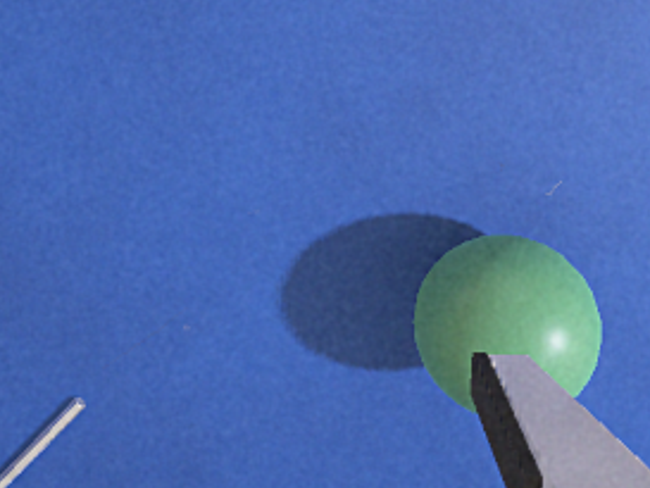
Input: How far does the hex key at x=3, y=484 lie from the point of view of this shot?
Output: Depth: 30.2 cm.
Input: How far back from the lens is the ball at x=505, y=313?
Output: Somewhere near 24 cm.
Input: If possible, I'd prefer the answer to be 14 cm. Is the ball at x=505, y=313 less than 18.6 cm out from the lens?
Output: no
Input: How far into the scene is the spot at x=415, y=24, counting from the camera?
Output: It's 25.8 cm away.
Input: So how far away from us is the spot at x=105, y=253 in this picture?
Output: The camera is 27.8 cm from the spot at x=105, y=253.
